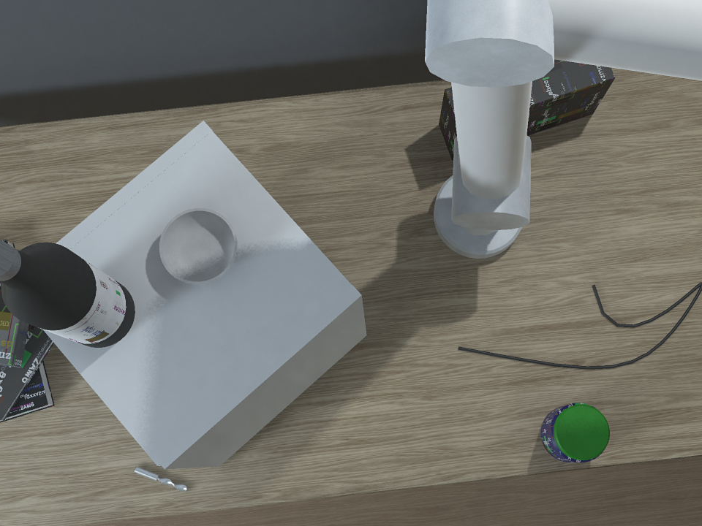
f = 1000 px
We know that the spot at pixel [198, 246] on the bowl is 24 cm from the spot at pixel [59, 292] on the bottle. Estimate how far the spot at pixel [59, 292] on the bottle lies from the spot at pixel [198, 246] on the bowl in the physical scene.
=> Straight line: 24 cm.
